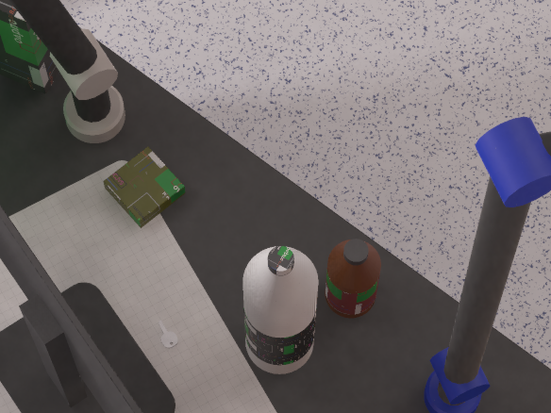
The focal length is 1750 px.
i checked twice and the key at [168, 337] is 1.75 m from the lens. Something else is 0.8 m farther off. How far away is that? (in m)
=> 2.55 m.
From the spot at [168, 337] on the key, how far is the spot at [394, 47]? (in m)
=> About 0.9 m.
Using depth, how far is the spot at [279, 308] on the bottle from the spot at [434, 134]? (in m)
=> About 0.96 m.
